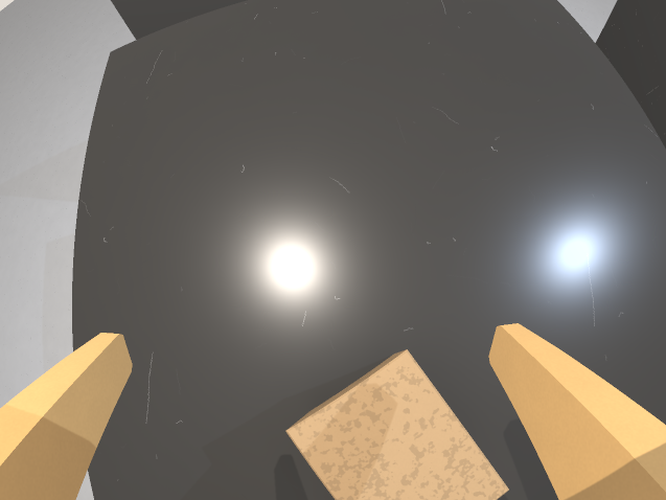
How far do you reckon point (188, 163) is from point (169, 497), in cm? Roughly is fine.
23cm
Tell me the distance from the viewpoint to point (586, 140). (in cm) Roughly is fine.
22cm
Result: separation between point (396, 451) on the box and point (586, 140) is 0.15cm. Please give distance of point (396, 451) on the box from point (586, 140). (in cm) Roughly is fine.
Roughly 26cm. The 0.15cm figure must have the wrong number or unit.
